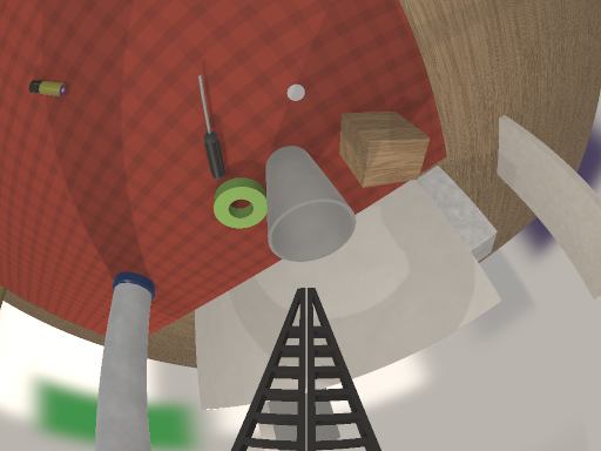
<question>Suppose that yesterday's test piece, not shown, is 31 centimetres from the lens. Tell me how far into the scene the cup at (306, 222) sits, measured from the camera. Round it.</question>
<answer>~27 centimetres.</answer>
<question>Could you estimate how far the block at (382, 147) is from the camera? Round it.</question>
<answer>~21 centimetres.</answer>
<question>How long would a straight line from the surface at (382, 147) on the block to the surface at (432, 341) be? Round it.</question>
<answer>~47 centimetres.</answer>
